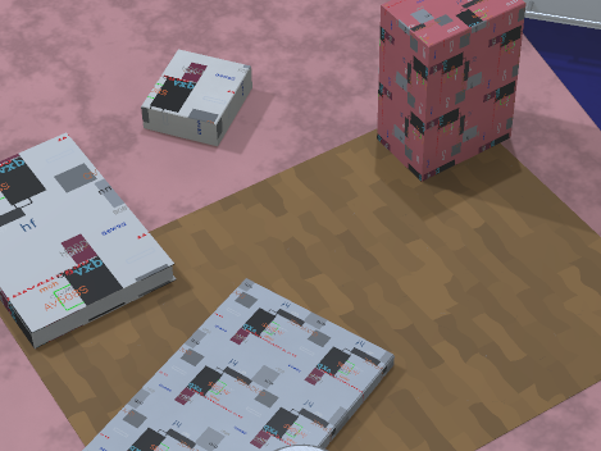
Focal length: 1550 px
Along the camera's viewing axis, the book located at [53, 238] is 49 inches out.
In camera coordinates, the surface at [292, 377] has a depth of 45 inches.
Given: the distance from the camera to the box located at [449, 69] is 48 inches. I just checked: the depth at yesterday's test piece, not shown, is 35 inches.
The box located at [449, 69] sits 48 inches from the camera.
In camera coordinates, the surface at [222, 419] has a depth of 44 inches.
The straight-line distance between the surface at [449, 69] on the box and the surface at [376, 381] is 10 inches.
